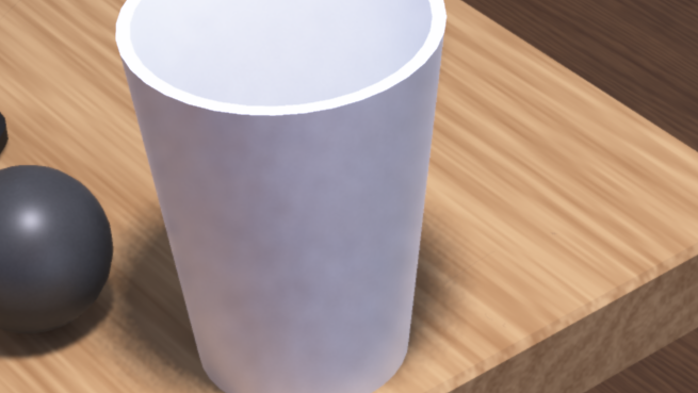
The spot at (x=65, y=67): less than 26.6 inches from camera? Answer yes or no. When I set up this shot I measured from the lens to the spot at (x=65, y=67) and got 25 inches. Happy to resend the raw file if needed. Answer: Yes.
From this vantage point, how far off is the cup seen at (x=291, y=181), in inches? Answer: 18.9 inches.
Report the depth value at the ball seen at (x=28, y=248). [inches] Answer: 20.7 inches.
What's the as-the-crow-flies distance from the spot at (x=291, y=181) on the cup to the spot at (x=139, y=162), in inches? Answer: 5 inches.
